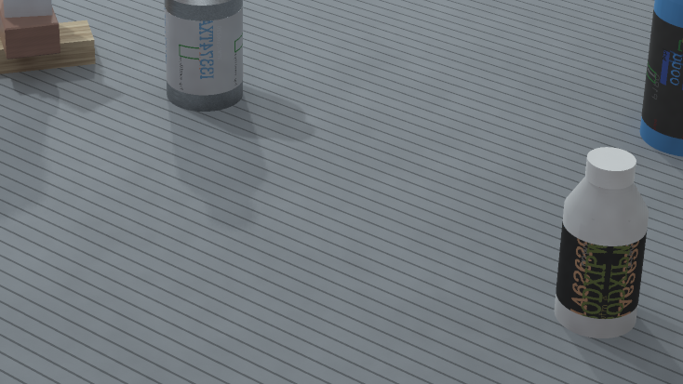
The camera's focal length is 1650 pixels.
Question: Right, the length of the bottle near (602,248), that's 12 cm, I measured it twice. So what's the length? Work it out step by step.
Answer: Physical size: about 12.0 cm (your figure)
There's nothing to calculate: the length is 12.0 cm.
